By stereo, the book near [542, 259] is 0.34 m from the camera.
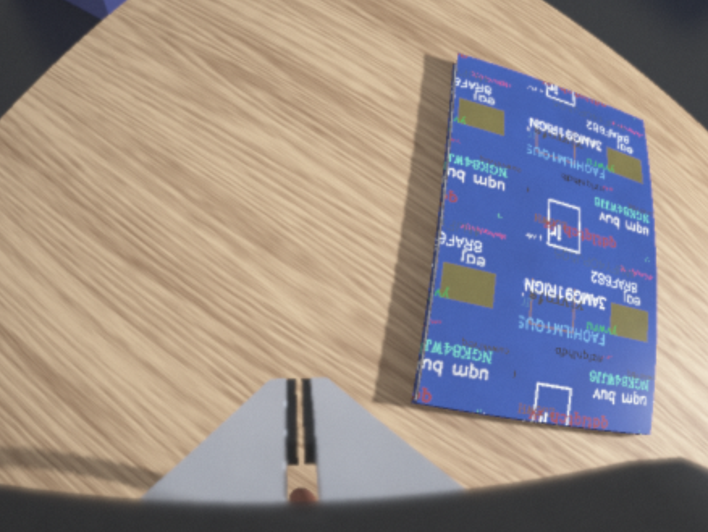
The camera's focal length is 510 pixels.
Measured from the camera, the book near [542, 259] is 0.34 m away.
